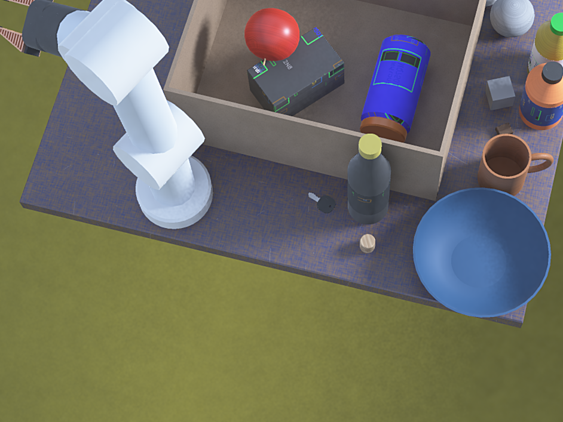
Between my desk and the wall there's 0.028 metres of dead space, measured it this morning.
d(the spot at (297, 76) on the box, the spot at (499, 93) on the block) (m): 0.3
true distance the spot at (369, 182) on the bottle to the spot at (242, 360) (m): 1.02
